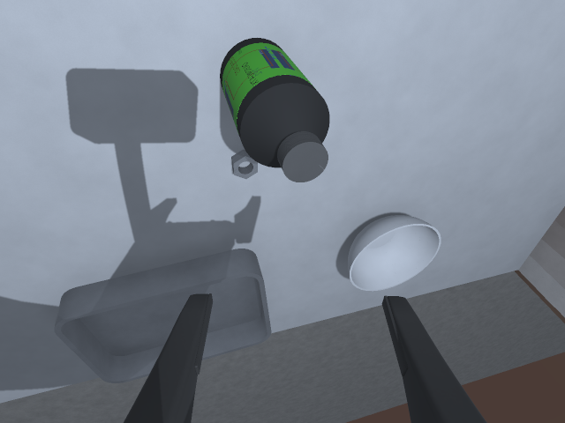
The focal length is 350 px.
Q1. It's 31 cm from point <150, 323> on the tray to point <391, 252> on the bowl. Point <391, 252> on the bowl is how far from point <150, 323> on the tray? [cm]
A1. 31 cm.

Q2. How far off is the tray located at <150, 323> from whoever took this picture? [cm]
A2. About 41.8 cm.

